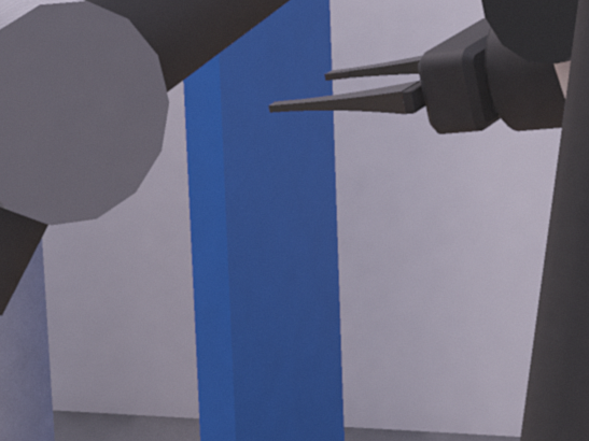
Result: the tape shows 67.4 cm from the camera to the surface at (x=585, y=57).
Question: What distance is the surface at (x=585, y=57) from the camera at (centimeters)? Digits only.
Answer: 67.4

